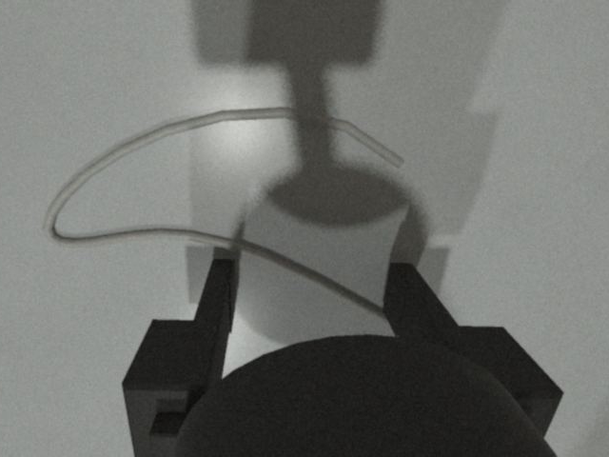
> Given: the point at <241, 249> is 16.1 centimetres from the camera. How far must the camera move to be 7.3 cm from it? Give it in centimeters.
8.8 cm.
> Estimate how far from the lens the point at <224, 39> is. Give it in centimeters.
13.3 cm.
